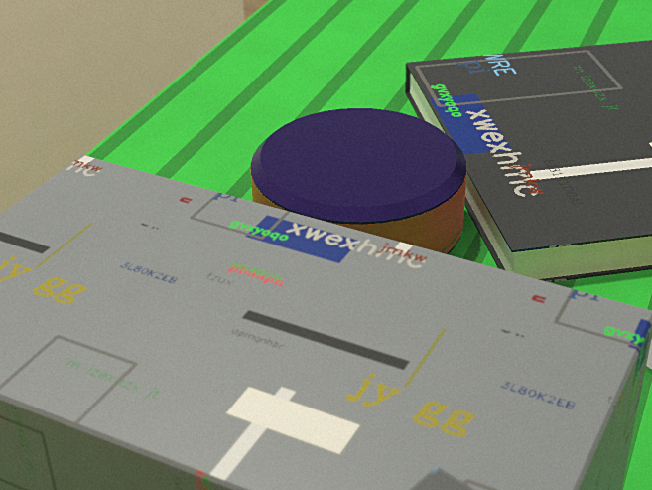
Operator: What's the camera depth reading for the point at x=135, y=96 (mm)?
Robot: It's roughly 1058 mm from the lens.
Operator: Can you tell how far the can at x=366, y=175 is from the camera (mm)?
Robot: I'd say 418 mm.
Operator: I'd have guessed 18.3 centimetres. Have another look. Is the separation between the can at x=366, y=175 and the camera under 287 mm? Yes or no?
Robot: no
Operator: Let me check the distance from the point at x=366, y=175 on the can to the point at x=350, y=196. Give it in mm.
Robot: I'd say 16 mm.
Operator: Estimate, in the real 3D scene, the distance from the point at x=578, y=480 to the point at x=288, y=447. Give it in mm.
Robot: Roughly 57 mm in a straight line.
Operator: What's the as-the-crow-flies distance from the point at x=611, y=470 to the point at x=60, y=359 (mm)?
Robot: Close to 129 mm.
